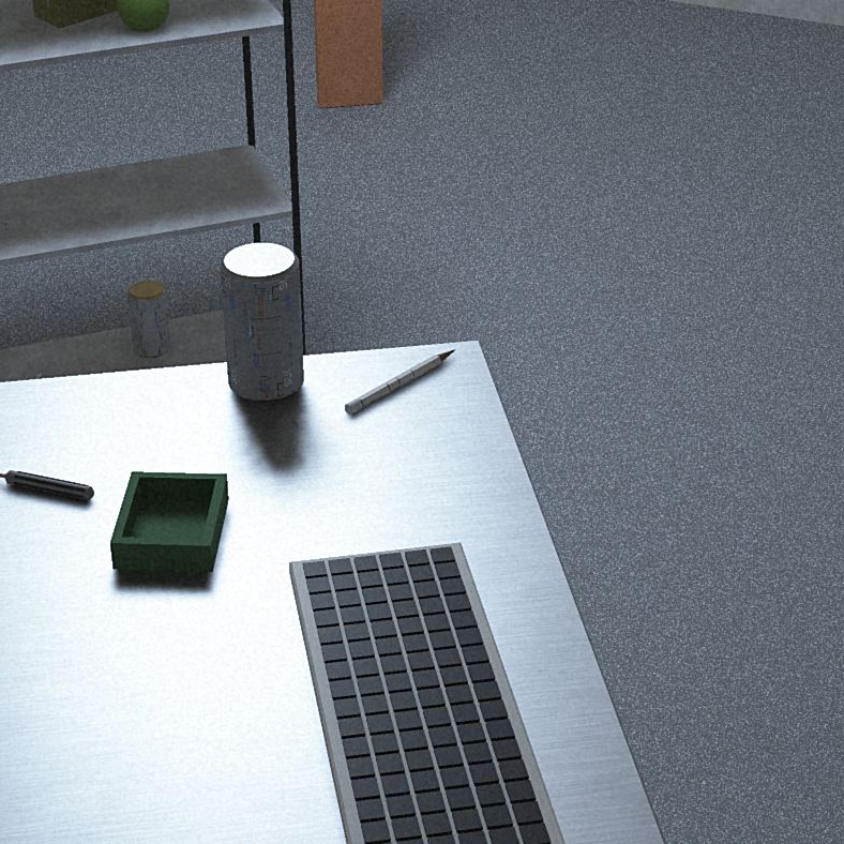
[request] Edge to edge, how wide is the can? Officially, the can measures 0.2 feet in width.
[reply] 0.2 feet
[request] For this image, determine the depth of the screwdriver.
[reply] 4.6 feet
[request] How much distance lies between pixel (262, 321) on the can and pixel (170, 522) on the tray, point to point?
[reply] 0.6 feet
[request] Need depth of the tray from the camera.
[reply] 4.5 feet
